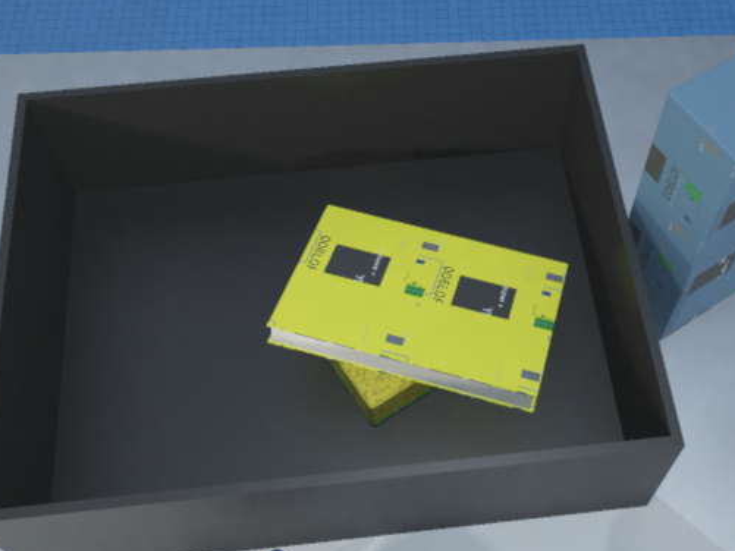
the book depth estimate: 68 centimetres.
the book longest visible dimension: 18 centimetres.
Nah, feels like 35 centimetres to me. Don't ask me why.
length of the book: 18 centimetres.
